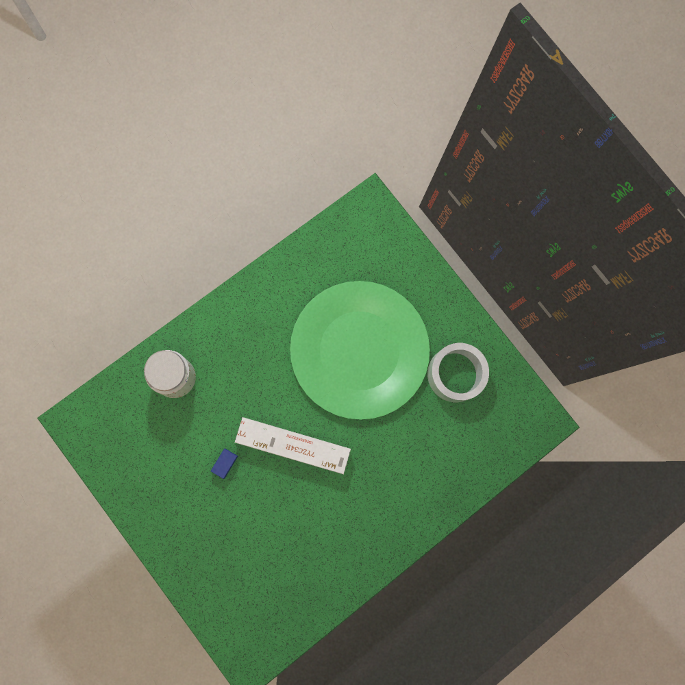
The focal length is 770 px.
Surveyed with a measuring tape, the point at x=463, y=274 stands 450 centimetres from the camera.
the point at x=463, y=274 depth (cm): 450
